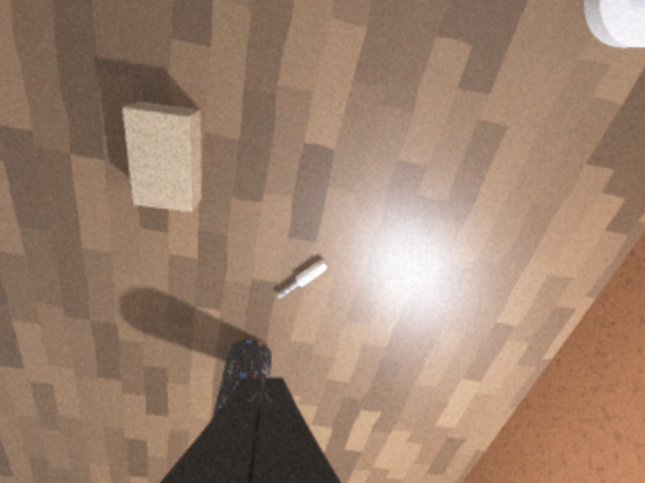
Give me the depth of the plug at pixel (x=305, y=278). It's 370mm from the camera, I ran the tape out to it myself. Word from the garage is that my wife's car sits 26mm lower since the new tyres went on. The camera is 370mm from the plug at pixel (x=305, y=278).
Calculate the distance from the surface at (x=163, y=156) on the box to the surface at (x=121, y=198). 84mm
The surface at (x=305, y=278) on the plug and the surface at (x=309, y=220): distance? It comes to 61mm.
